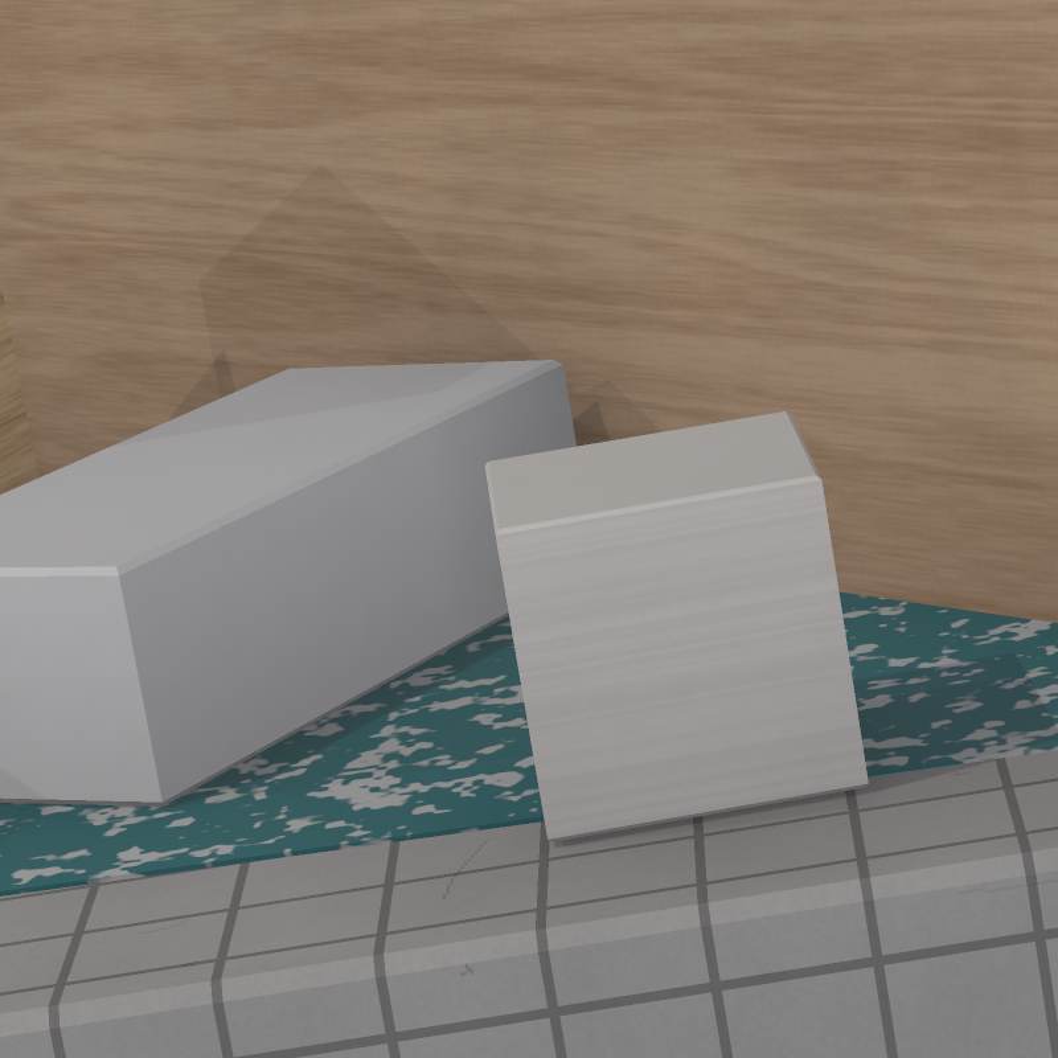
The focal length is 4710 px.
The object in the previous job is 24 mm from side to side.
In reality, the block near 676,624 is 38 mm wide.
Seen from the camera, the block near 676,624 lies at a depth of 547 mm.
